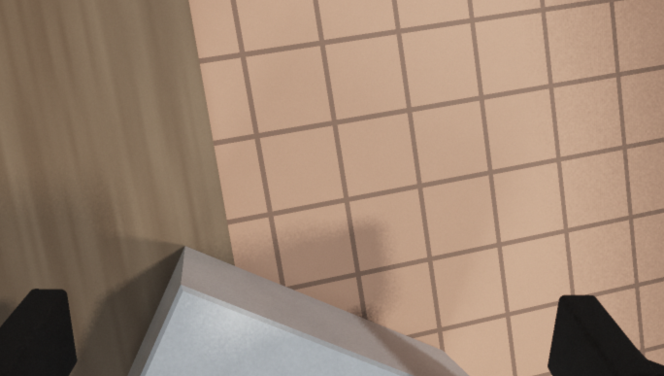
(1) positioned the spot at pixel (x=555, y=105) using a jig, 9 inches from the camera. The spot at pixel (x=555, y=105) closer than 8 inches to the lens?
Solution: no
